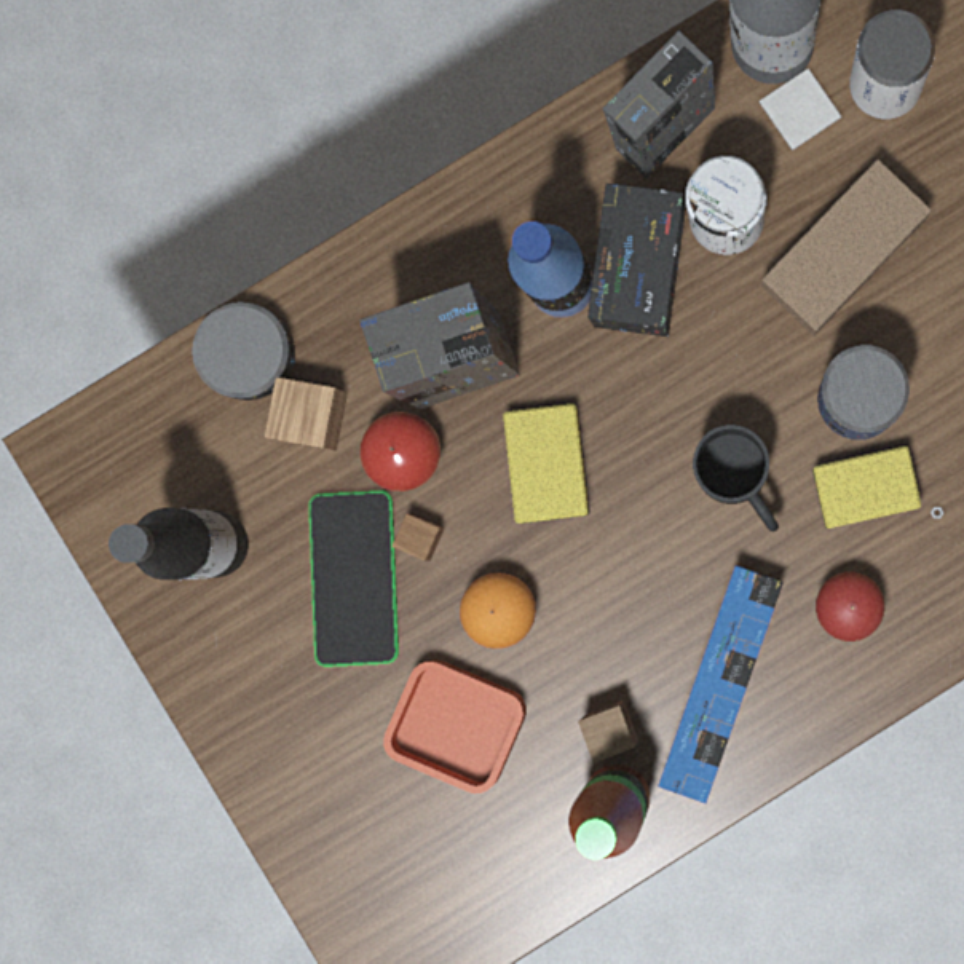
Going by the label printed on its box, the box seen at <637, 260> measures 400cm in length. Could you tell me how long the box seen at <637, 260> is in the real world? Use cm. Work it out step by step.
400cm can't be right, so I'll go by the picture.
Distance from the camera ~ 156.8 cm
Endpoints: (627, 330), (646, 189)
Apparent size = sqrt((646 - 627)**2 + (330 - 189)**2) = 142 px
Focal length ~ 1810 px
Physical size = distance from the camera * apparent size / focal length = 156.8 * 142 / 1810 = 12.3 cm
